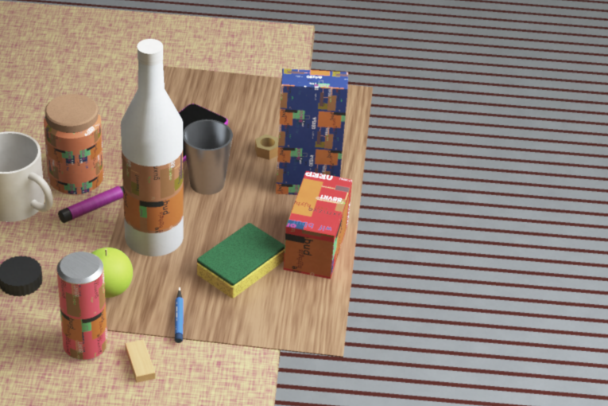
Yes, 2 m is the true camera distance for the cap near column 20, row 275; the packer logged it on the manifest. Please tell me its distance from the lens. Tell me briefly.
2 m, going by the figure you gave.
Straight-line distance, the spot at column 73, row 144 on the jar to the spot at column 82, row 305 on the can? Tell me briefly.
It comes to 0.3 m.
